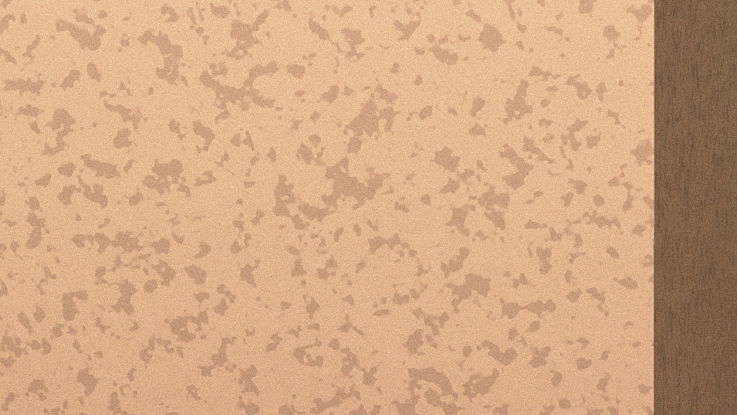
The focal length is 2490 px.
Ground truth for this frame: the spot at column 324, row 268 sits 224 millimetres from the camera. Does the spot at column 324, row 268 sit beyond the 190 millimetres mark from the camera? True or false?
true
